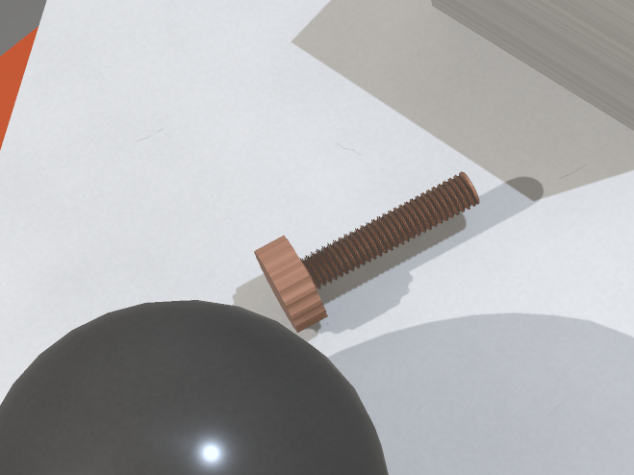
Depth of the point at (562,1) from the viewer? Approximately 29.9 cm
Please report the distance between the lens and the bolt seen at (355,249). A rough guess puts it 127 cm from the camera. Approximately 30.5 cm
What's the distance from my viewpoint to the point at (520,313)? Approximately 30.5 cm
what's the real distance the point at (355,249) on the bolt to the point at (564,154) Approximately 3.9 cm
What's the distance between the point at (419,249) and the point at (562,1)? Approximately 4.5 cm
